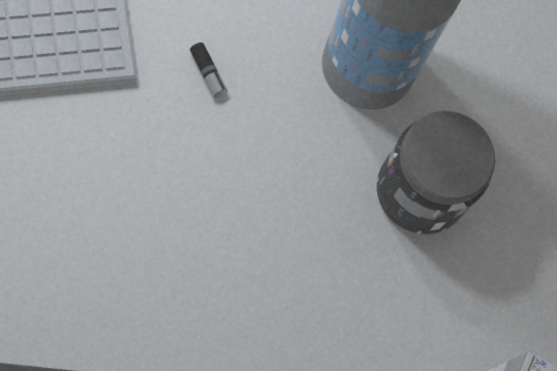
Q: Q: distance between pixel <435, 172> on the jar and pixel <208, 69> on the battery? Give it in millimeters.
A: 231mm
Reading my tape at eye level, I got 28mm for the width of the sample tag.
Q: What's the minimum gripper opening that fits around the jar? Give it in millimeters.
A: 81mm
